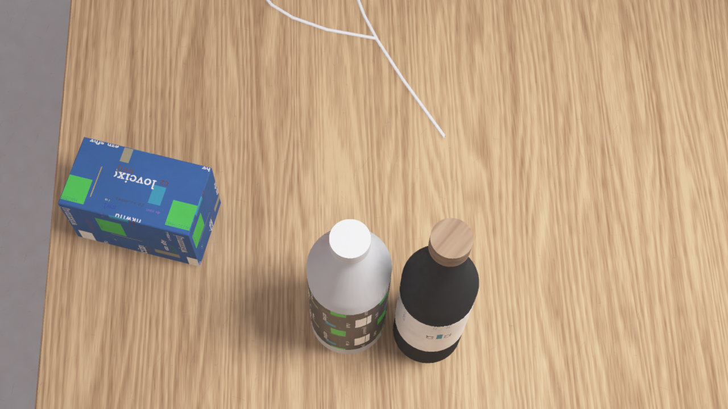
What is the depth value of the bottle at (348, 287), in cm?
Its depth is about 80.8 cm.
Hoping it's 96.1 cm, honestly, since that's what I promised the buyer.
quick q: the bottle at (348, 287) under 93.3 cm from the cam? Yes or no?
Yes
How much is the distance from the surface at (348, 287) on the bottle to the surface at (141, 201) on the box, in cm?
Somewhere around 21.7 cm.
